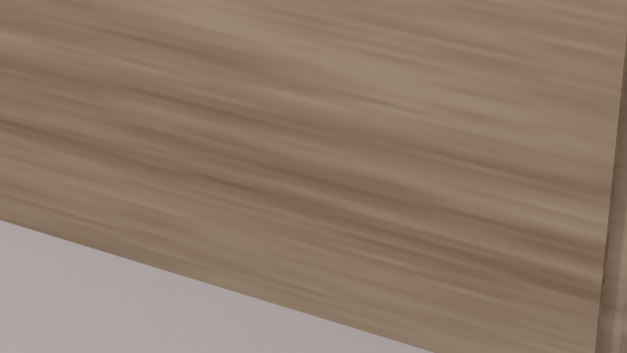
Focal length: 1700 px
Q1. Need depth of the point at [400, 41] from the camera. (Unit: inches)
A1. 22 in

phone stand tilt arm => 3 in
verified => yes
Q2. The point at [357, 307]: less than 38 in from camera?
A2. Yes

